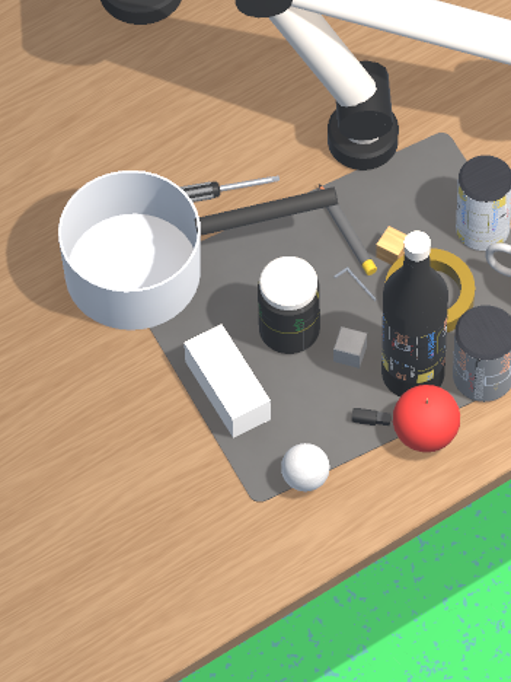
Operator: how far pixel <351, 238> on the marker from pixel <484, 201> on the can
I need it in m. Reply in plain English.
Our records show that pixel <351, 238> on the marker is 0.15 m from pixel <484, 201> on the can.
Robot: Based on your figure, 0.15 m.
